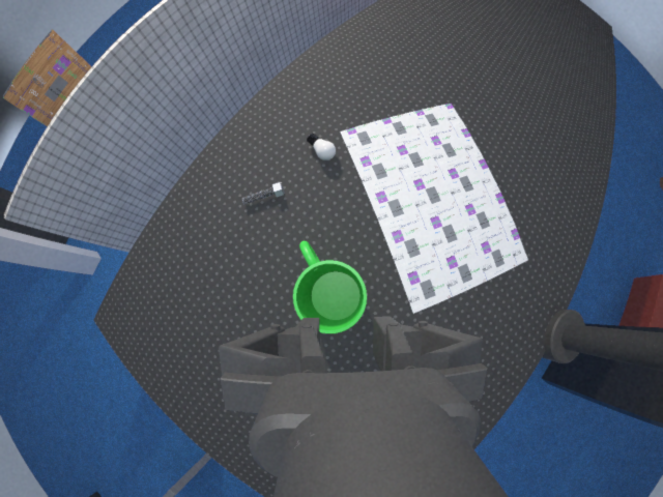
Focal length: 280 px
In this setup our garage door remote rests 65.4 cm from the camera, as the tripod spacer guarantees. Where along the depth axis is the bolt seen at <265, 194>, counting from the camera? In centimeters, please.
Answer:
approx. 39 cm
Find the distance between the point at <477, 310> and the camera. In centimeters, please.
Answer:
approx. 35.5 cm
